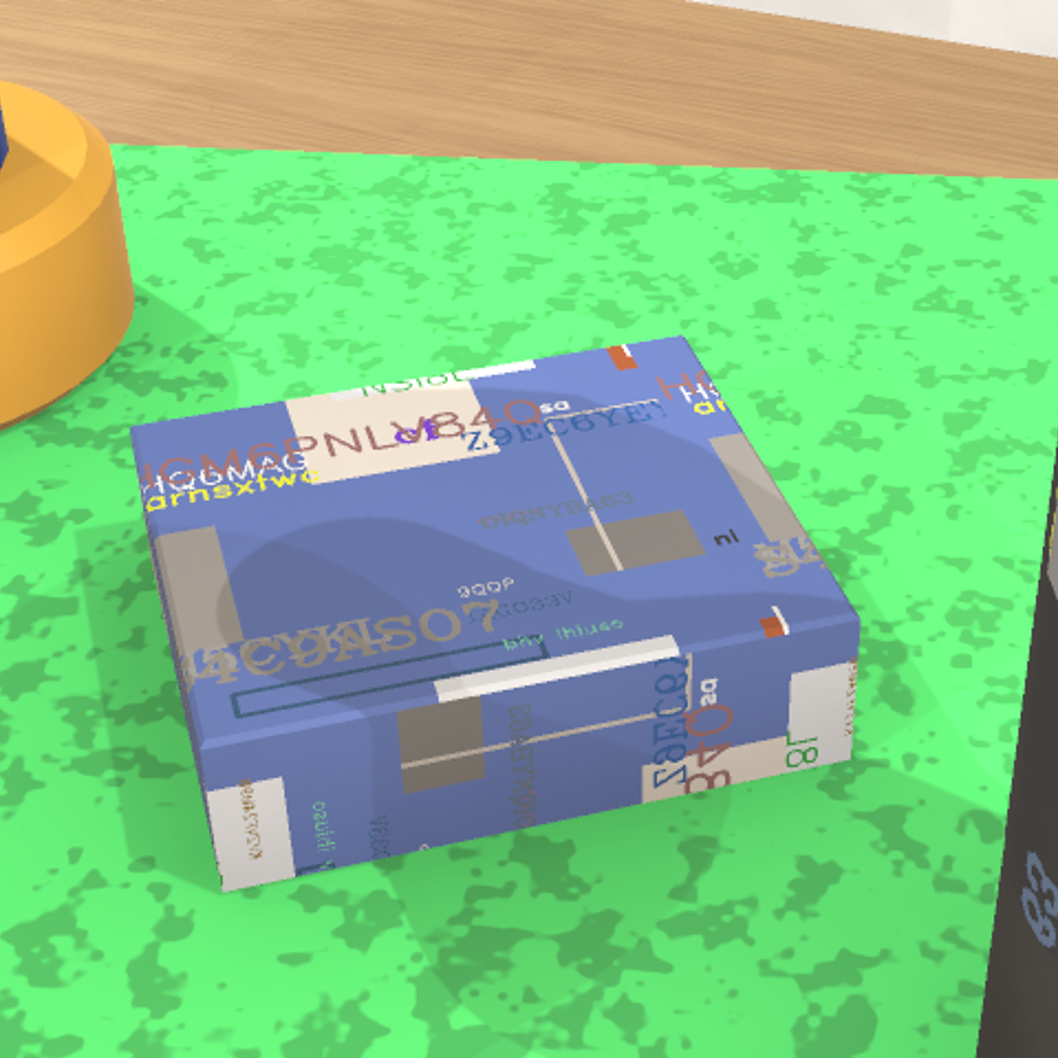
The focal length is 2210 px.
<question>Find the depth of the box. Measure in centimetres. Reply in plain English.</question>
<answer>The camera sees the box at a depth of 29.2 cm.</answer>
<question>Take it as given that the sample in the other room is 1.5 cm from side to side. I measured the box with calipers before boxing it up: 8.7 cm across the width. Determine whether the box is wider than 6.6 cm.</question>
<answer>Yes.</answer>
